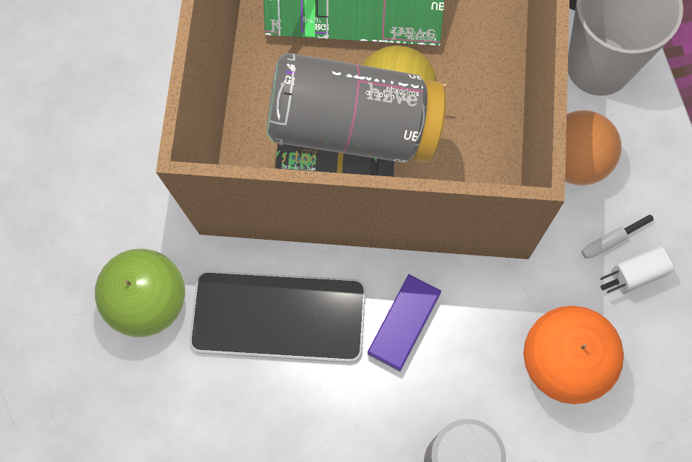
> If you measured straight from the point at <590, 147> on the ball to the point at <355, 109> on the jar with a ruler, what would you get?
~21.8 cm
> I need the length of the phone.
~15.1 cm
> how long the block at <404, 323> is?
~8 cm
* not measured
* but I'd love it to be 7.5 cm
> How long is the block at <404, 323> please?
~8 cm
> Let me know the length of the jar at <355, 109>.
~13.7 cm
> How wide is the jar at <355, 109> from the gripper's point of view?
~7 cm
